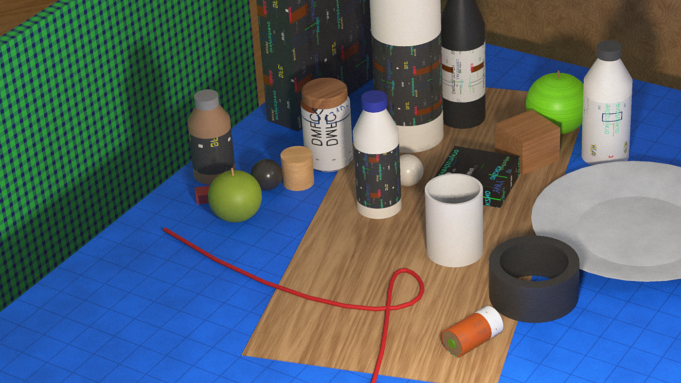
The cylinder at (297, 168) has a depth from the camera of 2.09 m.
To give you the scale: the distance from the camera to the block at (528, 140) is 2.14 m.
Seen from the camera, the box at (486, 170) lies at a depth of 2.12 m.
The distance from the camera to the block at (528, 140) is 2.14 m.
